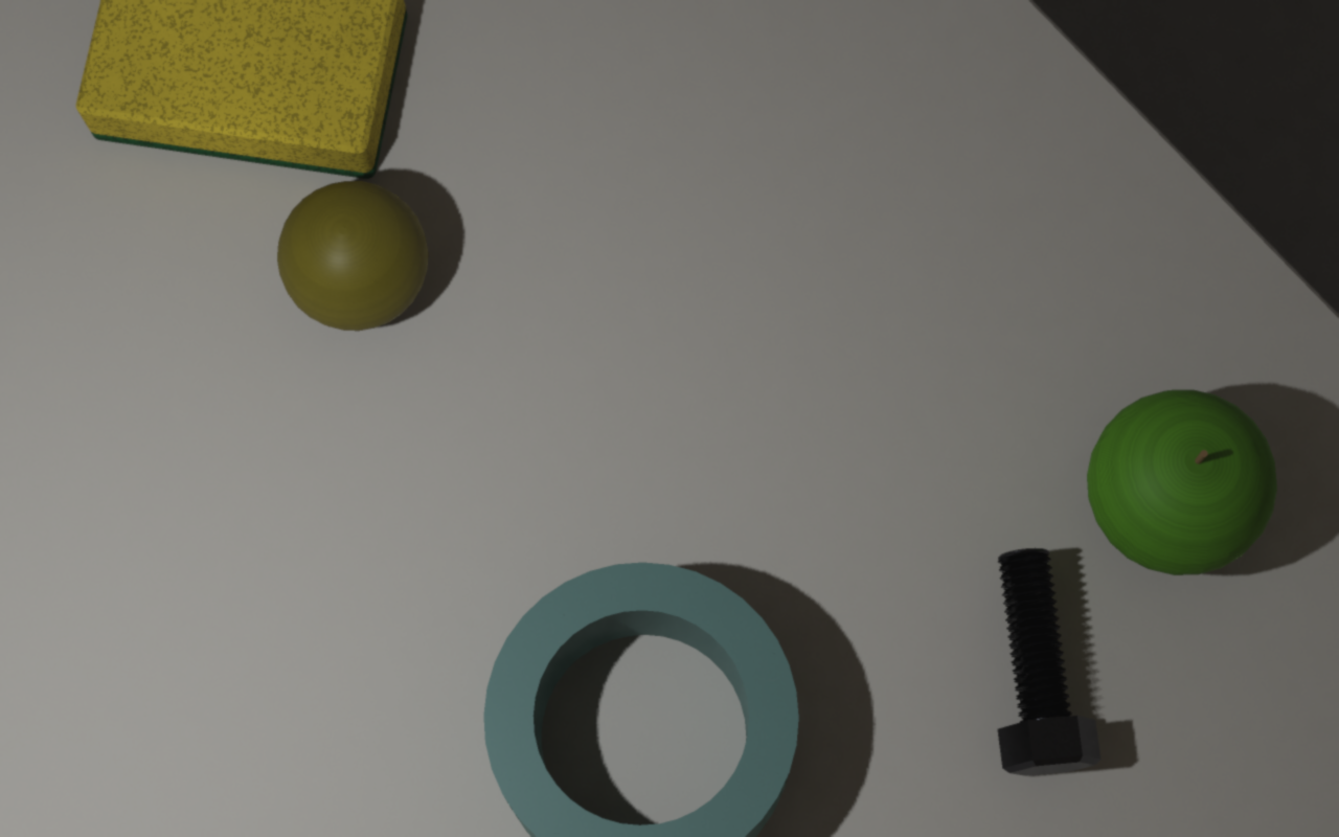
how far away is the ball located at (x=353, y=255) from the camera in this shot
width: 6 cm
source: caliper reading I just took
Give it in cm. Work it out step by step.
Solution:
Real span: about 6.0 cm, as given
Opposite edges: (277, 255), (427, 255)
Apparent span = 427 - 277 = 150 px
Focal length: about 2480 px
Depth = focal length * real span / apparent span = 2480 * 6.0 / 150 = 99.2 cm
